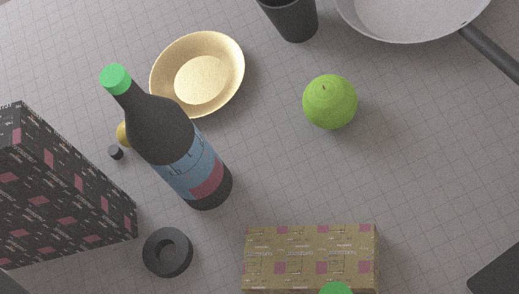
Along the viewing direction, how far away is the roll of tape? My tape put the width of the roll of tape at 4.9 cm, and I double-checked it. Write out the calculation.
Physical size = 4.9 cm (from the question)
Edge pixels: (149, 270), (185, 235)
Size in the image = √((185 - 149)² + (270 - 235)²) = 50 px
Focal length ≈ 770 px
Distance = focal length × physical size / size in the image = 770 × 4.9 / 50 = 75.5 cm
